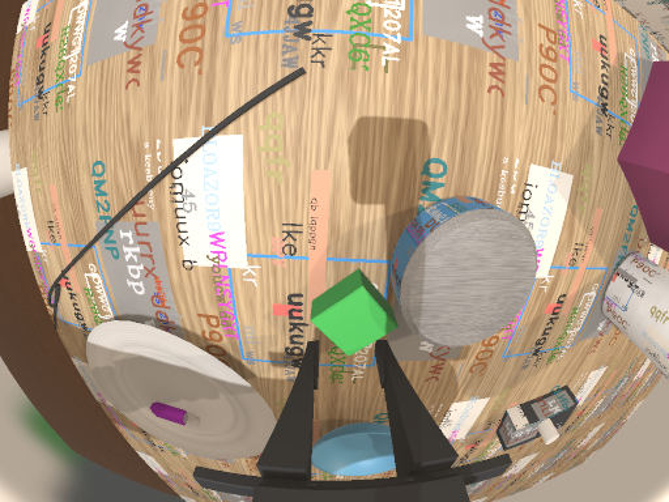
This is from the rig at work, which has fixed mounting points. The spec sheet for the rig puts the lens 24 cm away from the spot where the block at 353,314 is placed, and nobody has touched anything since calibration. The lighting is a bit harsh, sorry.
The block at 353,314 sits 24 cm from the camera.
